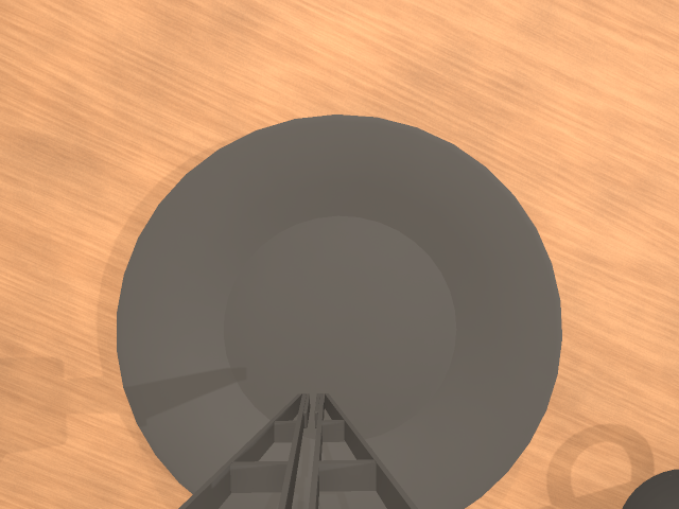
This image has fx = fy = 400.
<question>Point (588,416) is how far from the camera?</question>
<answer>21.8 centimetres</answer>
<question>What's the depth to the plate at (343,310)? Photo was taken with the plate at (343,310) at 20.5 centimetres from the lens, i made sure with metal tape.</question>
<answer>20.5 centimetres</answer>
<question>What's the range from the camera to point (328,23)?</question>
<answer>19.3 centimetres</answer>
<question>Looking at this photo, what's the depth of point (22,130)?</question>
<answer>19.6 centimetres</answer>
